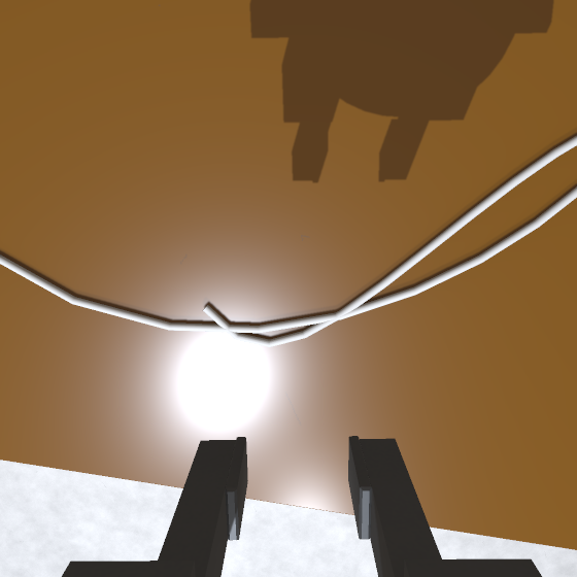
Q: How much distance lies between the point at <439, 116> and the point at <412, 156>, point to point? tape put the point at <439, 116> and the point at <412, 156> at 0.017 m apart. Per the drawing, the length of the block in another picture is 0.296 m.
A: 0.017 m
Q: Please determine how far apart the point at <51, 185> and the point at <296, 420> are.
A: roughly 0.146 m
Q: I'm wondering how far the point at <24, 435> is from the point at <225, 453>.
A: roughly 0.173 m
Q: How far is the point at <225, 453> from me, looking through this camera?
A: roughly 0.099 m
